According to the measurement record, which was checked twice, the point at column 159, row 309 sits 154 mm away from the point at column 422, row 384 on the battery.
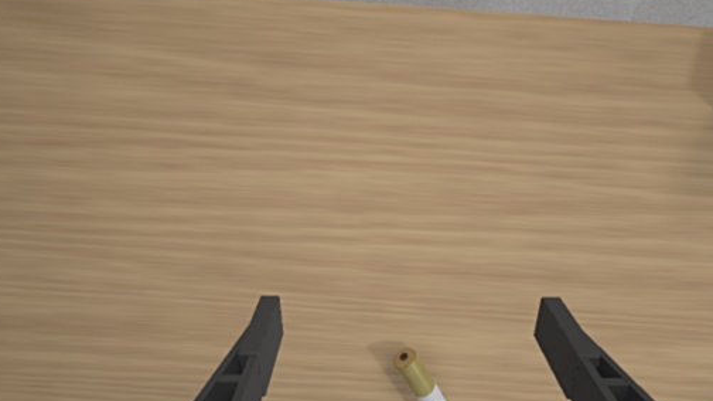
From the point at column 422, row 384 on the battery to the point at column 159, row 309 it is 154 mm.
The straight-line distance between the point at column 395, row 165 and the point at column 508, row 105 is 56 mm.
